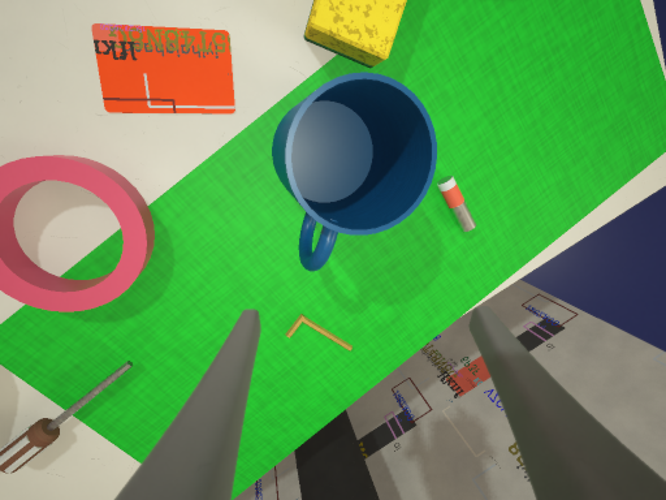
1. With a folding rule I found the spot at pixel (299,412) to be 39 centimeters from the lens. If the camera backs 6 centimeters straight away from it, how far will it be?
45 centimeters
